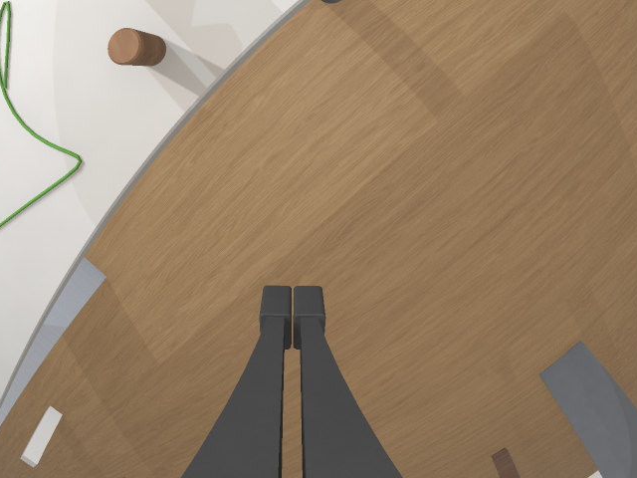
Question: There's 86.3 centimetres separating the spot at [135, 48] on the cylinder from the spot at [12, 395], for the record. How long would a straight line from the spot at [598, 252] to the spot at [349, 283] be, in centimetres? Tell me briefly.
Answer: 106.9 centimetres

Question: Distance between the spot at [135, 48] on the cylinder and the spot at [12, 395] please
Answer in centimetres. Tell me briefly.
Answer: According to the information above, 86.3 centimetres.

